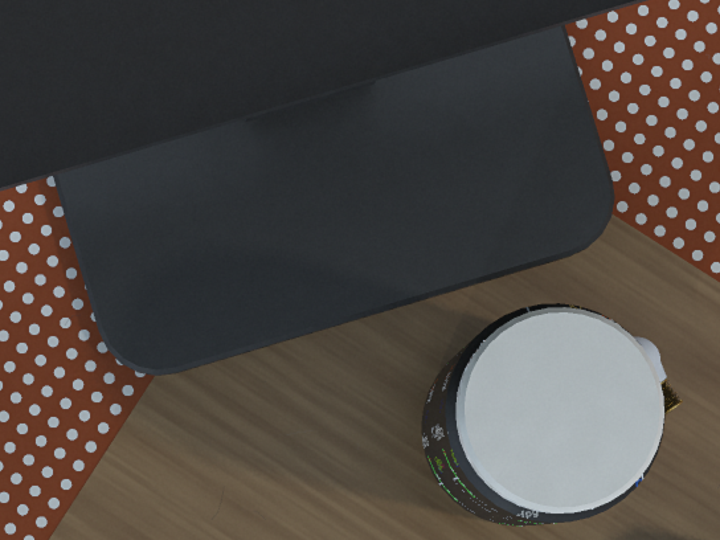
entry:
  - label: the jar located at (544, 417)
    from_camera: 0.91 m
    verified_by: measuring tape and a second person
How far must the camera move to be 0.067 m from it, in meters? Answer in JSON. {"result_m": 0.843}
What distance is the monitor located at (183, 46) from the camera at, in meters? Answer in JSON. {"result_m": 0.815}
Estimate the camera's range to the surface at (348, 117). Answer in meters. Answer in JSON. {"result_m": 1.058}
